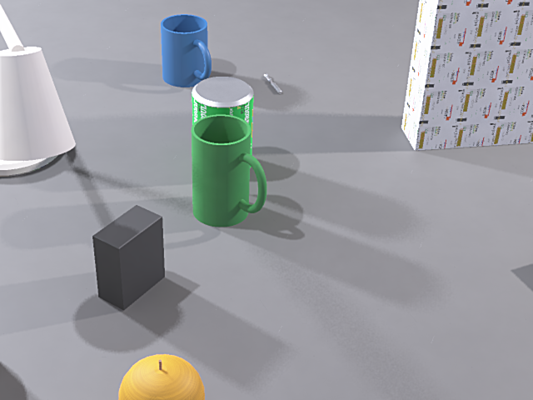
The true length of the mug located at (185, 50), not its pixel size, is 4.3 inches.
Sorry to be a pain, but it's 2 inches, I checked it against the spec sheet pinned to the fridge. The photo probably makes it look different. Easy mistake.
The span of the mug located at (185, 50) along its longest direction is 2 inches.
